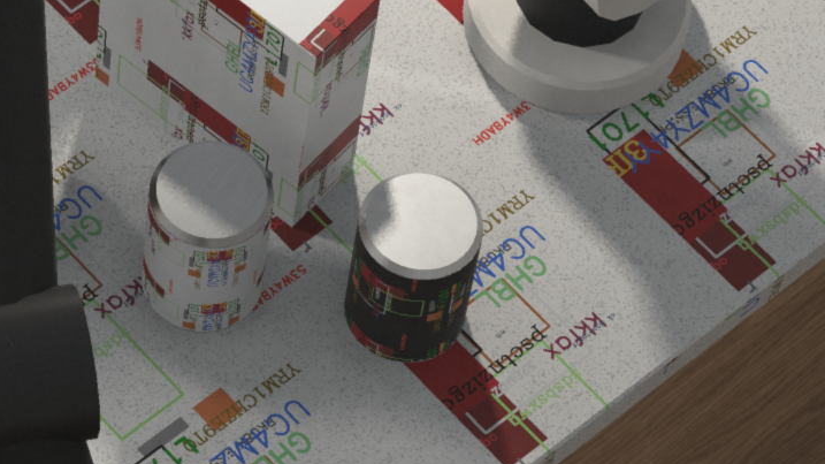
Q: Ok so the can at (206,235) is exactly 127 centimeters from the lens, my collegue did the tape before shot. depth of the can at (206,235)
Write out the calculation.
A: Depth = 127.0 cm (from the question)
No estimate is needed, so the answer is 127.0 cm.
